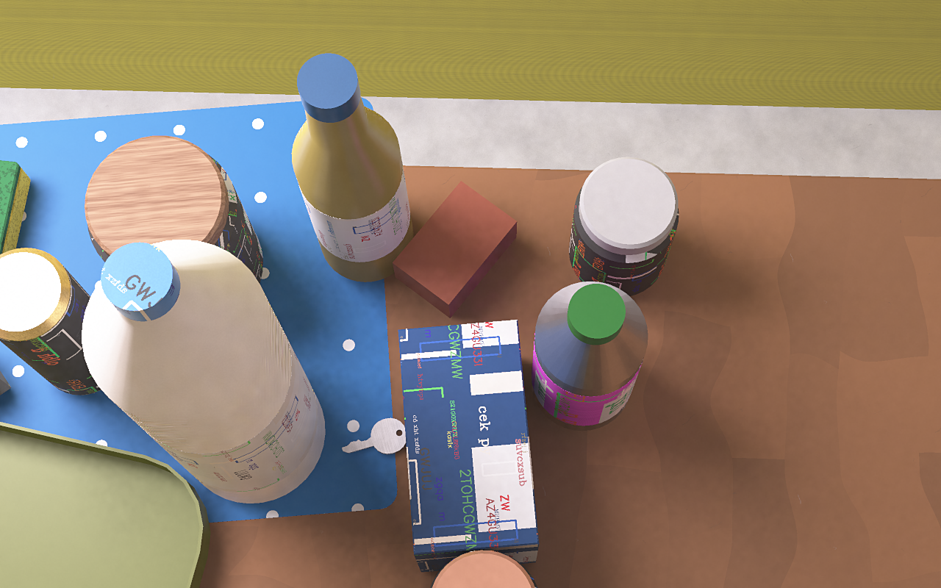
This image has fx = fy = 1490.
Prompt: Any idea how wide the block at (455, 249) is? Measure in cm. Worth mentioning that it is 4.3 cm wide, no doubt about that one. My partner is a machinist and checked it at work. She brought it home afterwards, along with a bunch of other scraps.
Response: That's given as 4.3 cm.

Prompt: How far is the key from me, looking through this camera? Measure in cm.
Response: The depth is 80.1 cm.

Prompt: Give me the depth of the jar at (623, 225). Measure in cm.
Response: The camera is 75 cm from the jar at (623, 225).

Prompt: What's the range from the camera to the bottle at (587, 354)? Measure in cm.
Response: It's 69.8 cm away.

